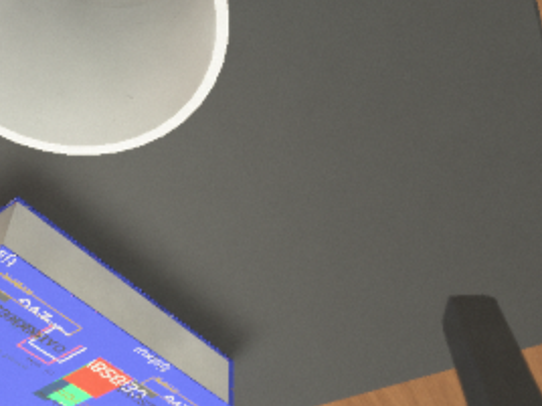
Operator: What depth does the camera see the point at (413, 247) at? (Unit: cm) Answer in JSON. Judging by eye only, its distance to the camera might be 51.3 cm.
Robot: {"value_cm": 37}
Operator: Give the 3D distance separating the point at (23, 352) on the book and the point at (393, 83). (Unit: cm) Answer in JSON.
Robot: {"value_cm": 22.6}
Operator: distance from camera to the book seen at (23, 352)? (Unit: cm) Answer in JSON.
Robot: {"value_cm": 36}
